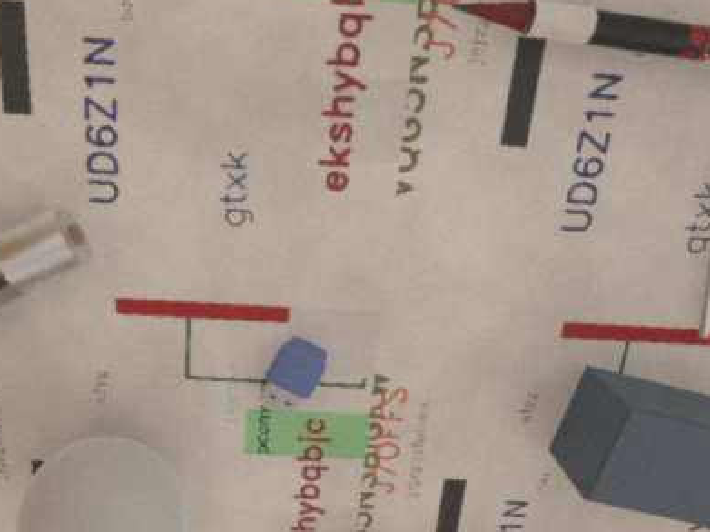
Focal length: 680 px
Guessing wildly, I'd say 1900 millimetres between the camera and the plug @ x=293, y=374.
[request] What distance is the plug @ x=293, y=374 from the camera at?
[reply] Depth: 241 millimetres.
